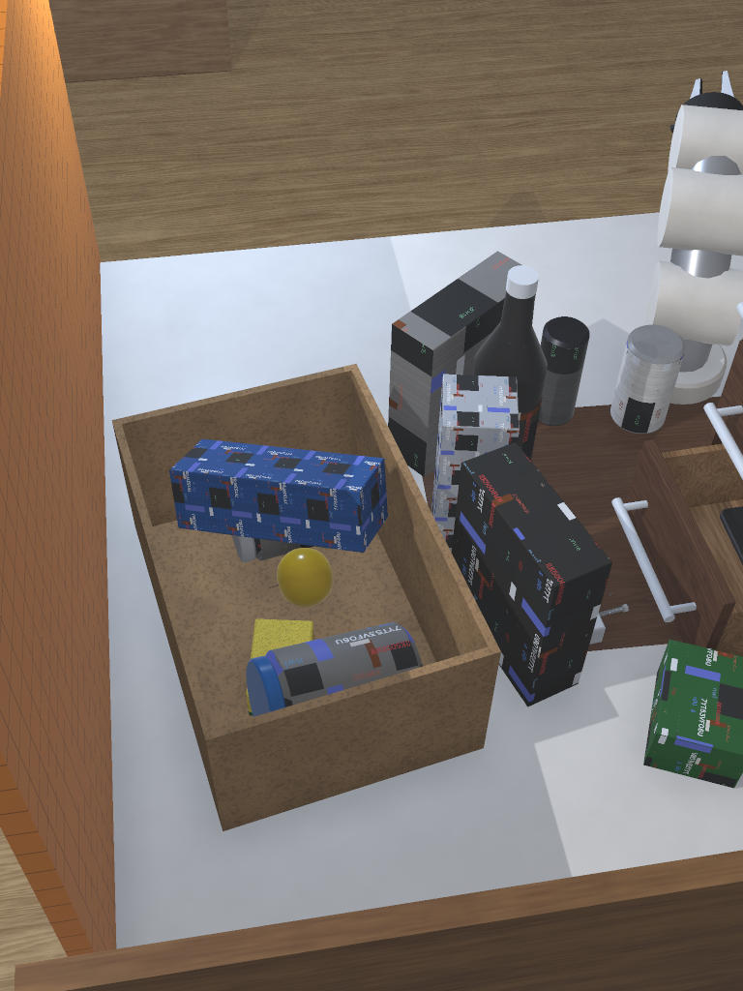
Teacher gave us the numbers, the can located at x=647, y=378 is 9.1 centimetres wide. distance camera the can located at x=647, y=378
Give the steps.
Physical span = 9.1 cm (as stated)
Edge pixels: (619, 372), (674, 386)
Apparent span = √((674 - 619)² + (386 - 372)²) = 57 px
Focal length ≈ 1170 px
Depth = focal length · physical span / apparent span = 1170 · 9.1 / 57 = 186.8 cm
